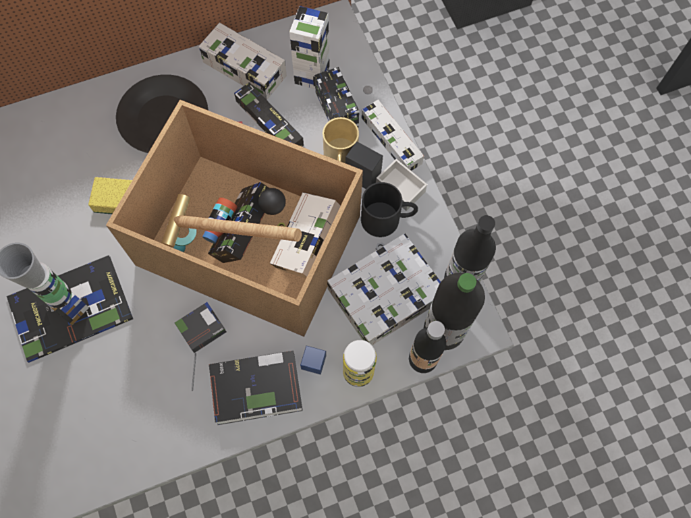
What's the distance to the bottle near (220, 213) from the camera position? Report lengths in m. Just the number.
1.59
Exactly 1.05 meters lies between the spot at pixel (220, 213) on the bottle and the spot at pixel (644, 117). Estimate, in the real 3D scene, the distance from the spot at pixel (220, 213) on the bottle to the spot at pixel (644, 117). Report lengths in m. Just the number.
1.05
